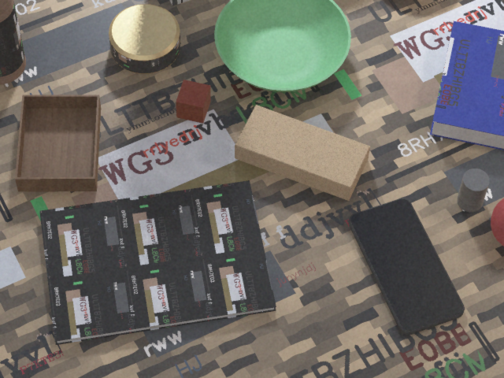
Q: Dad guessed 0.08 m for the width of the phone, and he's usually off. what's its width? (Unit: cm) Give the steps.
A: Distance: about 151.3 cm
Edges: (376, 280), (435, 251)
Apparent size = sqrt((435 - 376)^2 + (280 - 251)^2) = 66 px
Focal length: about 1380 px
Real size = distance * apparent size / focal length = 151.3 * 66 / 1380 = 7.2 cm
